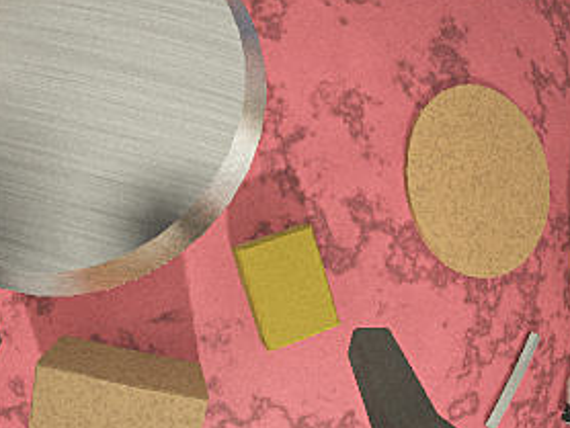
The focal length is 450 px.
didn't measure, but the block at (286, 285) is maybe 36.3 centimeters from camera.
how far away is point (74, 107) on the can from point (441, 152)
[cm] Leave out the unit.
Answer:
18.5
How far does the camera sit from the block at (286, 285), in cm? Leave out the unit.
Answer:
17.1
